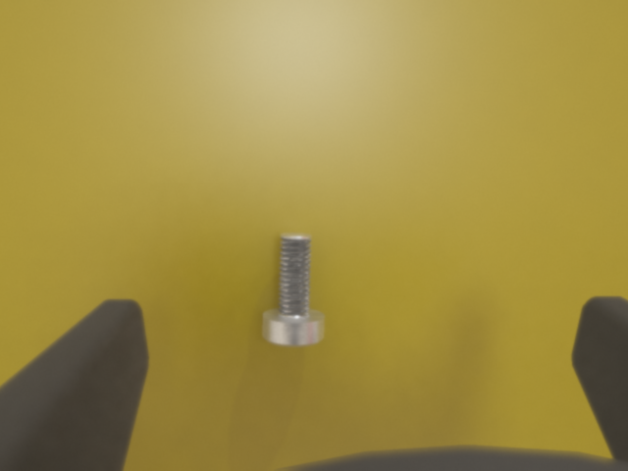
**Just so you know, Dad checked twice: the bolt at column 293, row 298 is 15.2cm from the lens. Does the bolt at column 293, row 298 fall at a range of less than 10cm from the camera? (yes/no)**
no

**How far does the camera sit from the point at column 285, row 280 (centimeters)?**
~15.2cm

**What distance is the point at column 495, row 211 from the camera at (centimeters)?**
~16.6cm

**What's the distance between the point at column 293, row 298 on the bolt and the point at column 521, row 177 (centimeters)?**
~7cm

